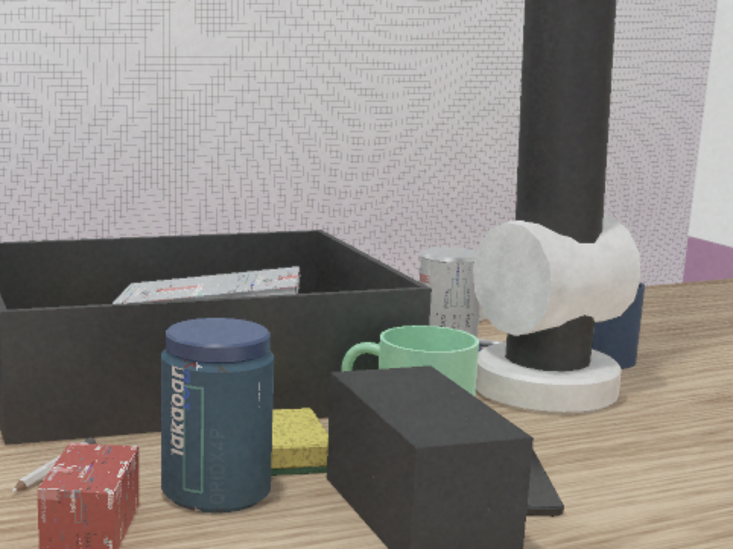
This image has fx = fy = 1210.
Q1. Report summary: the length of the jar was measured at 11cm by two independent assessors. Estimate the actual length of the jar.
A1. 11cm

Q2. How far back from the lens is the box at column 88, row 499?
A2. 62.2cm

